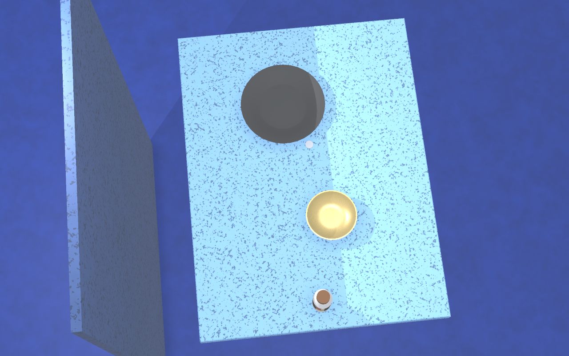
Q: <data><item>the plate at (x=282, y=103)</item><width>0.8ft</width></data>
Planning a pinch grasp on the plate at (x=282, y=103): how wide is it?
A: 0.8ft
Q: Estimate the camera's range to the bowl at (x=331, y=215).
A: 8.2ft
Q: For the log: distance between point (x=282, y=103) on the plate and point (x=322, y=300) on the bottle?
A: 2ft
